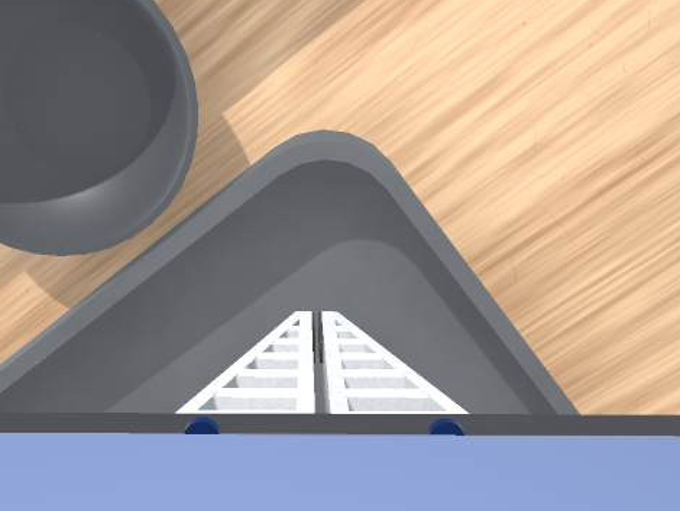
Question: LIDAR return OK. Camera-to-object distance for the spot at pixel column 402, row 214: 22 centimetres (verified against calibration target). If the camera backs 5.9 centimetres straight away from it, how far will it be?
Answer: Going by the figure you gave, it's 27.9 centimetres.

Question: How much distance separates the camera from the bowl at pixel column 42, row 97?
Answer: The camera is 20.2 centimetres from the bowl at pixel column 42, row 97.

